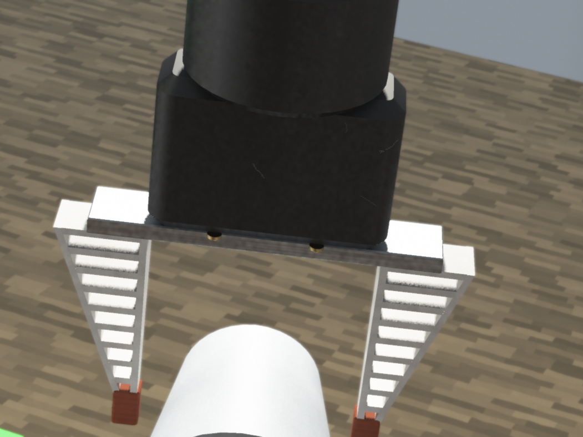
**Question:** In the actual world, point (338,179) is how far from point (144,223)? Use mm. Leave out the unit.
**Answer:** 68

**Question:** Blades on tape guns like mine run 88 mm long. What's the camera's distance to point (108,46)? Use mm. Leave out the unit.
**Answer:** 4794

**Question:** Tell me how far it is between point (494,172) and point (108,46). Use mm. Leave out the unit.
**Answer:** 1092

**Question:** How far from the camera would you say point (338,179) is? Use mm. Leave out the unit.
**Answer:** 605

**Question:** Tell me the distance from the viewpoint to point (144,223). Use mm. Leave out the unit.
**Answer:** 623

